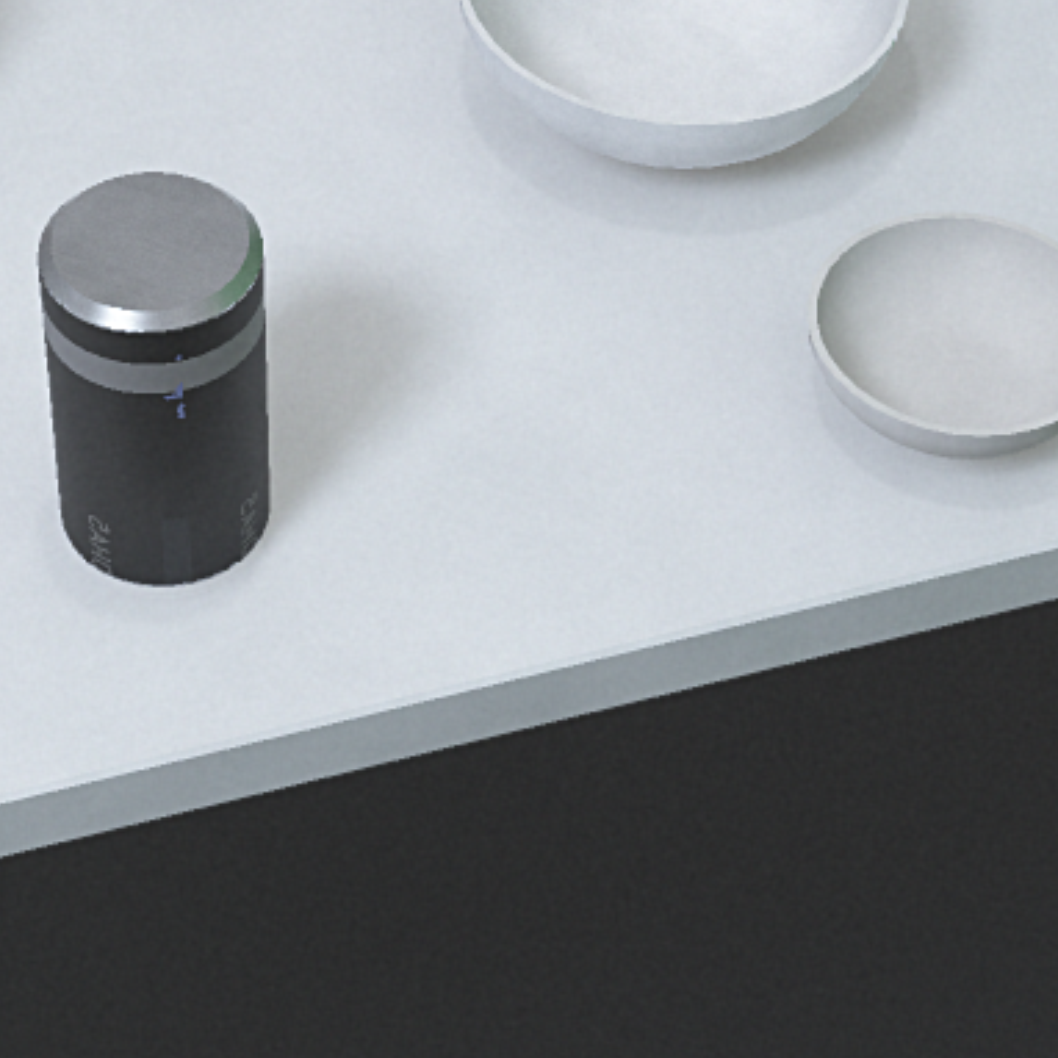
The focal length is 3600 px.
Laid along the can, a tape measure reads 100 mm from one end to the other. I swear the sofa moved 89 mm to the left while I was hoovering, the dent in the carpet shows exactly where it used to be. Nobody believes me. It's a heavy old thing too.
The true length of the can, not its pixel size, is 100 mm.
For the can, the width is 48 mm.
